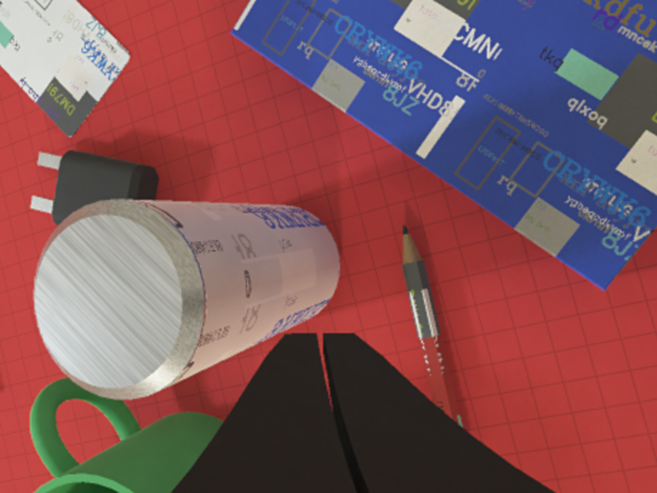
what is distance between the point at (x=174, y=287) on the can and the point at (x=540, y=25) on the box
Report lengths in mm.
158
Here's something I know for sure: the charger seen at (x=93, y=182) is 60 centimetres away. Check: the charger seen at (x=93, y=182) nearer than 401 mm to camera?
No
